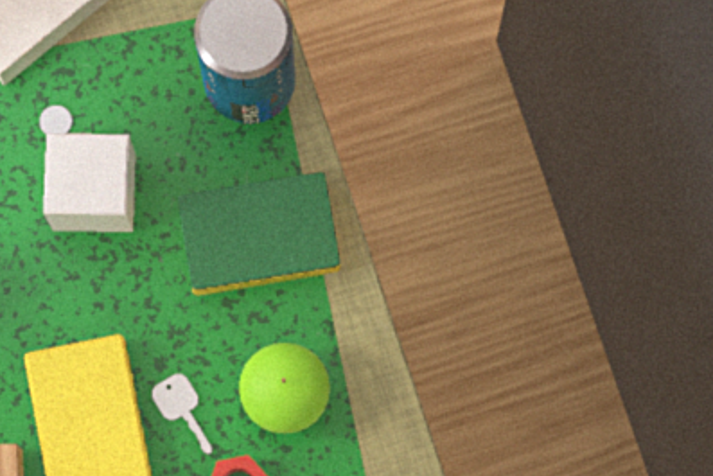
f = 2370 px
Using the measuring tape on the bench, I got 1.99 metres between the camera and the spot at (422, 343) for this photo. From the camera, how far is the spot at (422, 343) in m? 1.99 m
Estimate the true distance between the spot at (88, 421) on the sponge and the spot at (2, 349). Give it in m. approx. 0.07 m
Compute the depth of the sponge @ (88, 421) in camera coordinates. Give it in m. approx. 1.3 m
